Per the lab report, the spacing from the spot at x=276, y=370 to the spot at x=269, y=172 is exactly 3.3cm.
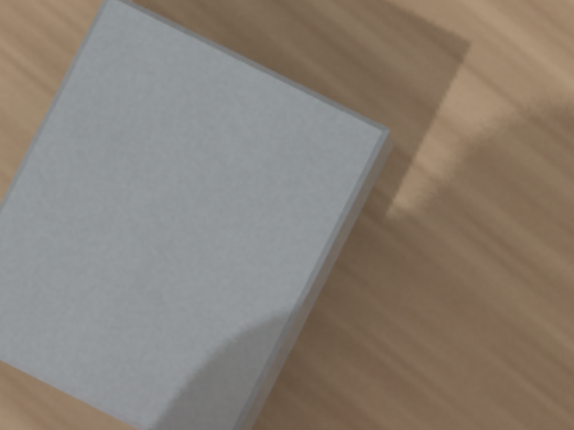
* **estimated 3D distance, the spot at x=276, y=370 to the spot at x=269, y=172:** 3.3cm.
